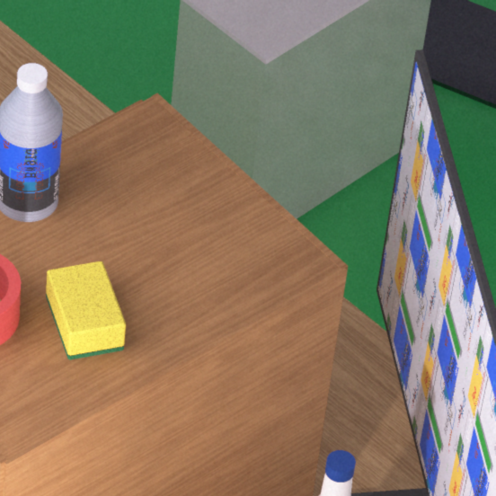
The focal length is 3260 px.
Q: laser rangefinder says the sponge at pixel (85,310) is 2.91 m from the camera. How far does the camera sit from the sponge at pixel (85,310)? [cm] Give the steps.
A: Depth ≈ 291.0 cm, as given
So the depth is 291.0 cm.
